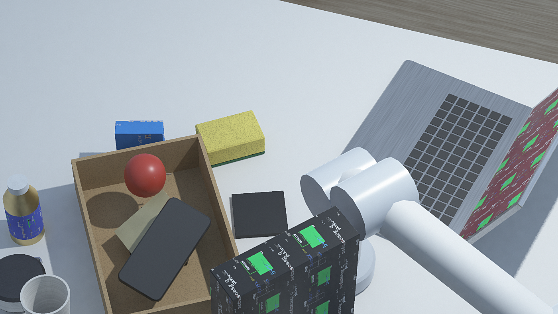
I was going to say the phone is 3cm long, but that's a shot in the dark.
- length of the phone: 15cm
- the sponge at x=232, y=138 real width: 9cm
